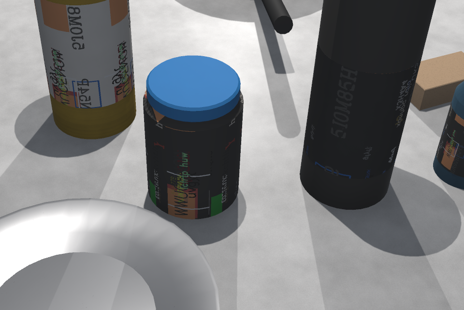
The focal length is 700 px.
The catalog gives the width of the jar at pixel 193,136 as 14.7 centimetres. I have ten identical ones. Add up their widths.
Going by the figure you gave, it's 147 centimetres.
